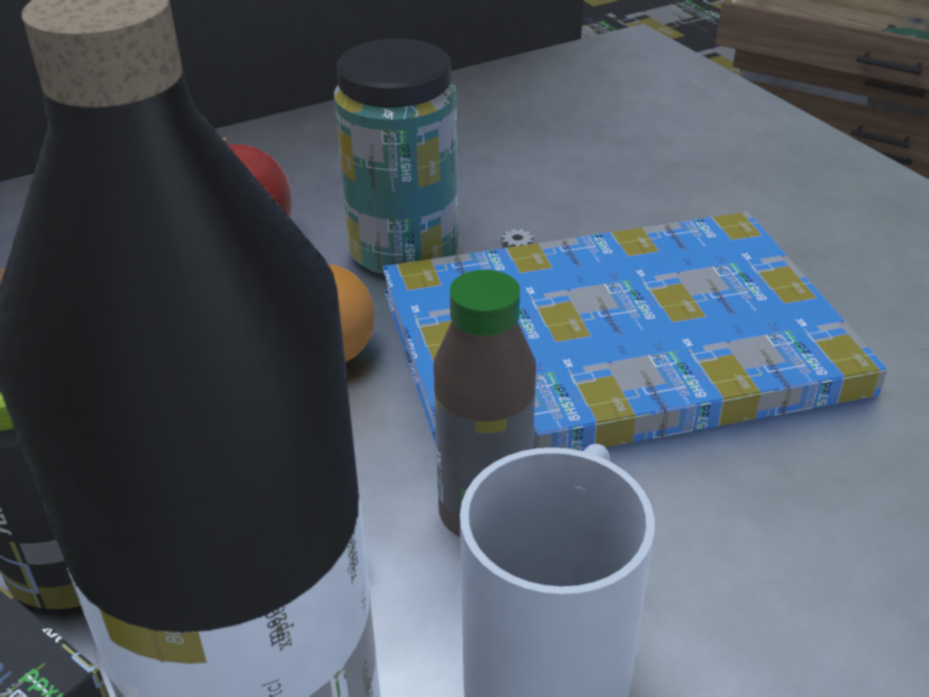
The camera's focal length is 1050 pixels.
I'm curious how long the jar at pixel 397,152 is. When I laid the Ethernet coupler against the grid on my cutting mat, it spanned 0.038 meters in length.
It's about 0.14 meters long.
